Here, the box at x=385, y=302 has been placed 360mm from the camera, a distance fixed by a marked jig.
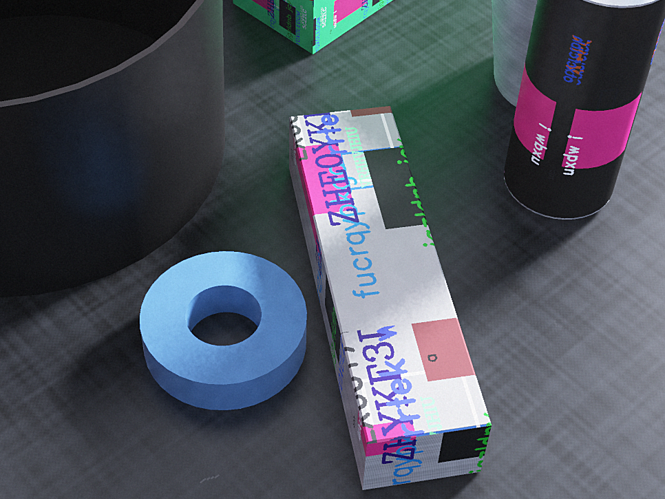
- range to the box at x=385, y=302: 360mm
